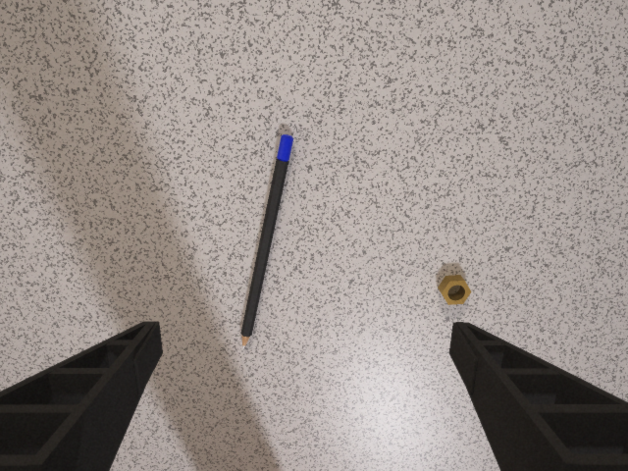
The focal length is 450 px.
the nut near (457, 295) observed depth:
0.282m.
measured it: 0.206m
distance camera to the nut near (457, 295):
0.206m.
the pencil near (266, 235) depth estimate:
0.191m.
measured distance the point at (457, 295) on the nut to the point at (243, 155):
0.113m.
